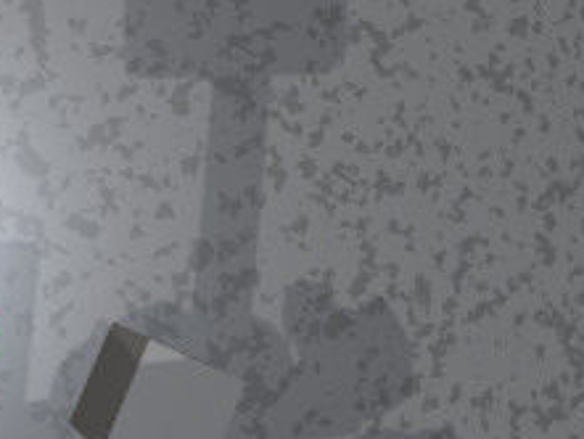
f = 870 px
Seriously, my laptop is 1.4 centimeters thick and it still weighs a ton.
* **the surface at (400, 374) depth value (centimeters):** 25
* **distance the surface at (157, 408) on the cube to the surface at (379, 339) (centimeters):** 8
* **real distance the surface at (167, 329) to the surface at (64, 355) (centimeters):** 3
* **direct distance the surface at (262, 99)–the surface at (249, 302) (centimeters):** 5
